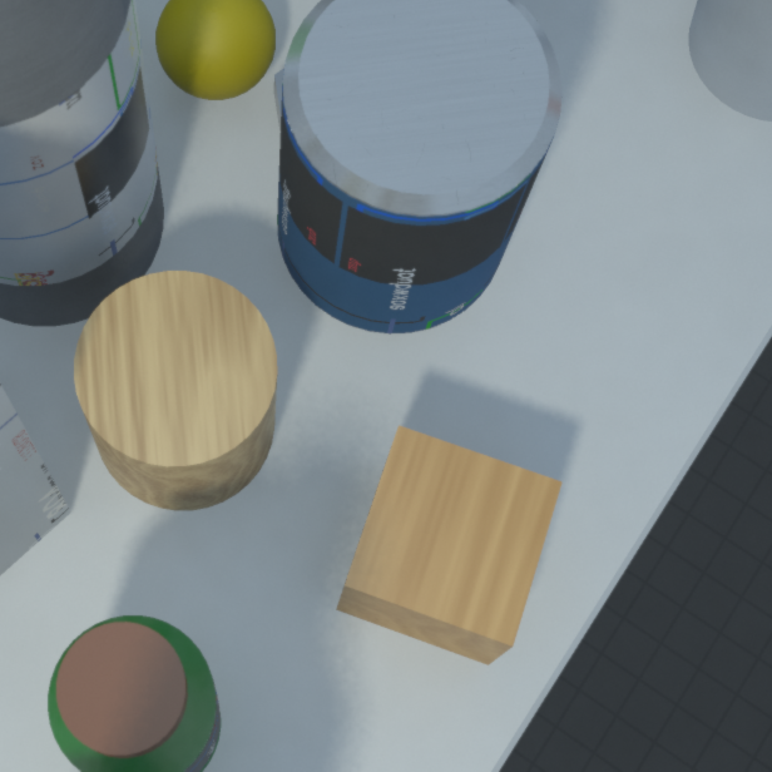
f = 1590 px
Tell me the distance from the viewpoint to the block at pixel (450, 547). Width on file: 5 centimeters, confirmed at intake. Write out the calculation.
True size ~ 5.0 cm, as given
Edge pixels: (367, 519), (533, 576)
Size in pixels = sqrt((533 - 367)**2 + (576 - 519)**2) = 176 px
Depth = focal length * true size / size in pixels = 1590 * 5.0 / 176 = 45.2 cm
